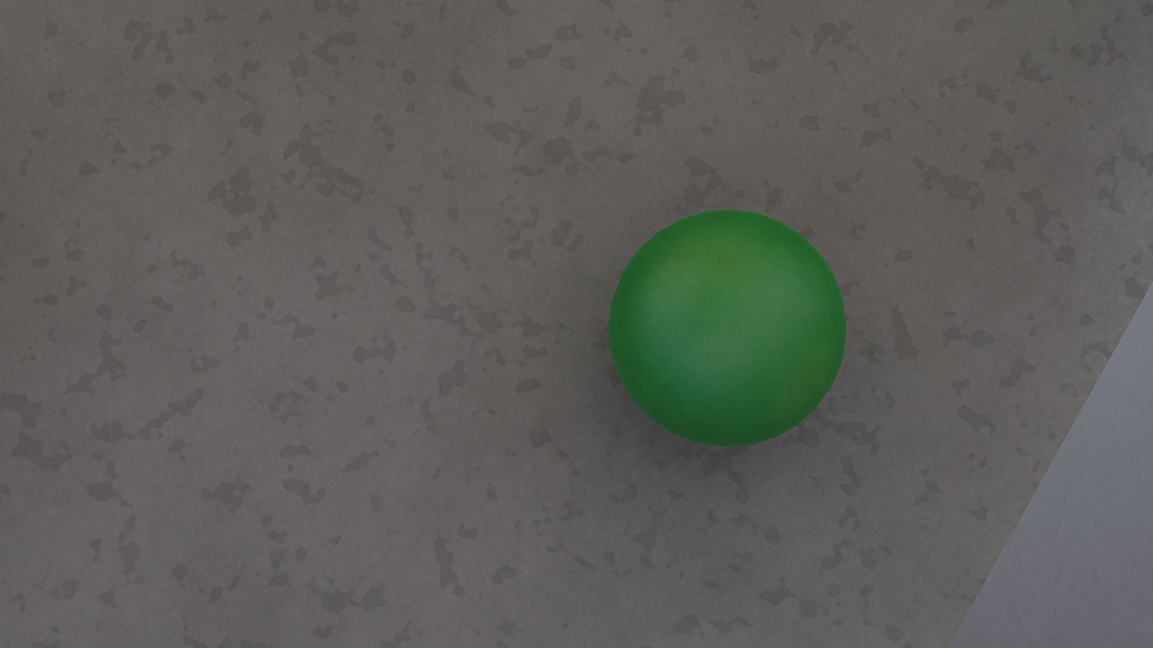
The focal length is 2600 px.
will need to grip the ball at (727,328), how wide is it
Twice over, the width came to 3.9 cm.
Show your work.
True size = 3.9 cm (given)
No estimate is needed, so the answer is 3.9 cm.
